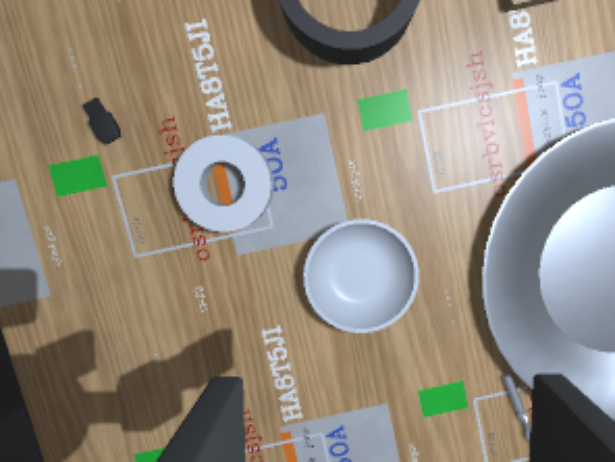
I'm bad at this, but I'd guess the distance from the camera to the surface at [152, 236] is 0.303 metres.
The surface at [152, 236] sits 0.407 metres from the camera.
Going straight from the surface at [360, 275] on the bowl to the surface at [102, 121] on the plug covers 0.218 metres.
